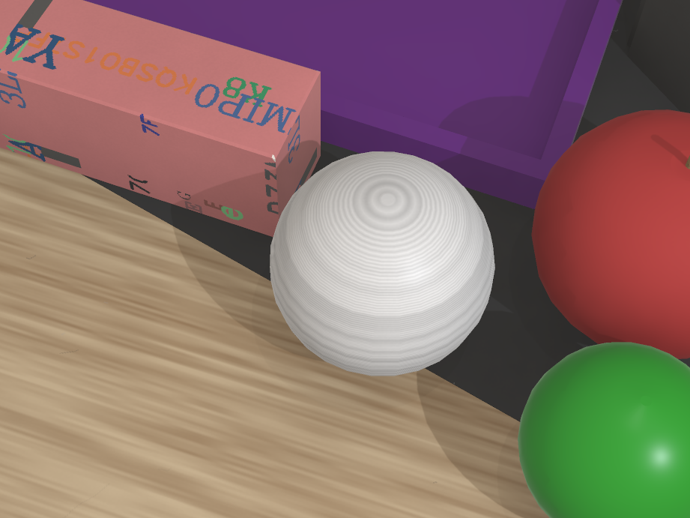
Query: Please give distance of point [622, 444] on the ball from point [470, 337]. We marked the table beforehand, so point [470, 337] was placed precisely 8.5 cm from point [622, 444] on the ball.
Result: 8.5 cm
